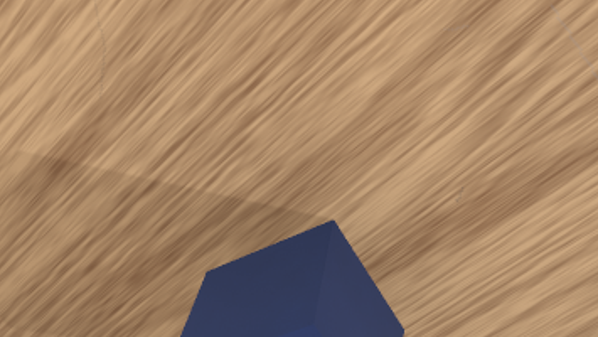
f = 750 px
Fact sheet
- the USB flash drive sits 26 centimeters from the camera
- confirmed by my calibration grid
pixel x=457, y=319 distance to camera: 24 centimeters.
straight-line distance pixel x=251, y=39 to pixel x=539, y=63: 8 centimeters.
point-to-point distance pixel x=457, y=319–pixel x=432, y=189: 5 centimeters.
